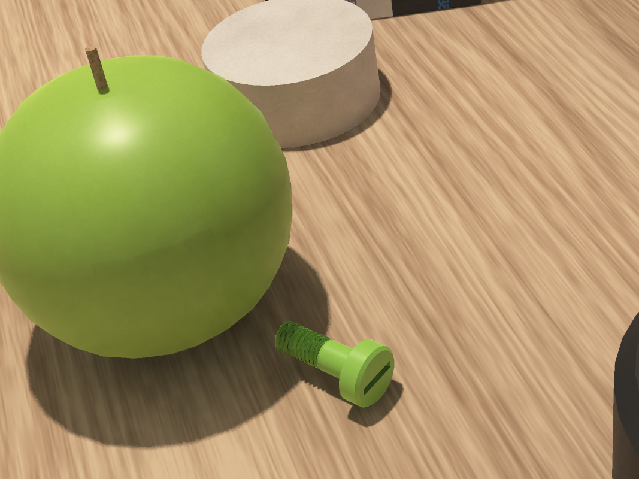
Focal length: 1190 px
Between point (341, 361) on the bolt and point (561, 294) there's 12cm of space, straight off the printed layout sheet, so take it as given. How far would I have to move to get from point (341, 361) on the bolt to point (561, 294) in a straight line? 12cm
